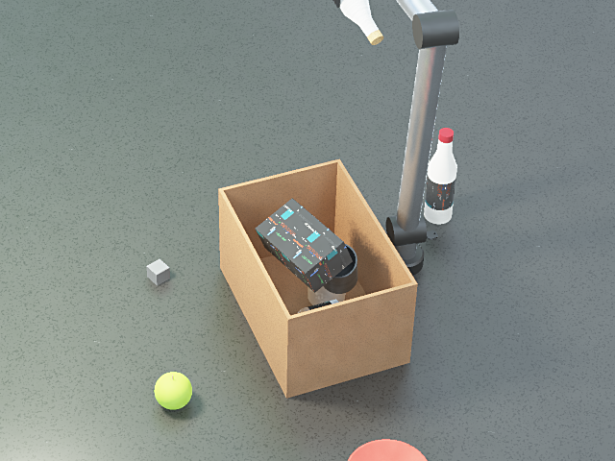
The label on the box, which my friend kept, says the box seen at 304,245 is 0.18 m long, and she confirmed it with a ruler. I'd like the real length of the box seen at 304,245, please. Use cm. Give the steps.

Actual span = 18.0 cm (as stated)
So the length is 18.0 cm.
